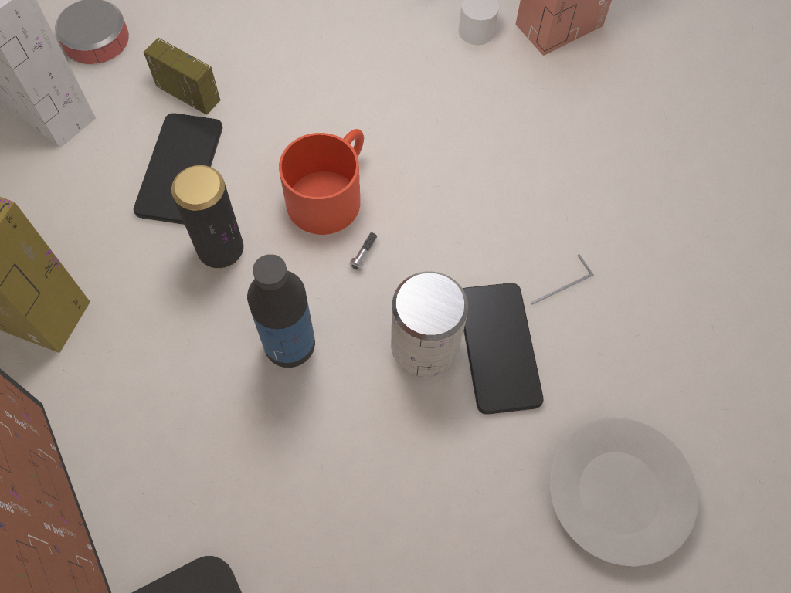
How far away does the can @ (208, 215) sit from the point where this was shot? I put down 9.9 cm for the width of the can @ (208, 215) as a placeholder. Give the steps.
Physical size ≈ 5.1 cm
Endpoints: (184, 224), (232, 209)
Apparent size = sqrt((232 - 184)^2 + (224 - 209)^2) = 50 px
Focal length ≈ 820 px
Distance from the camera = focal length * physical size / apparent size = 820 * 5.1 / 50 = 83.6 cm
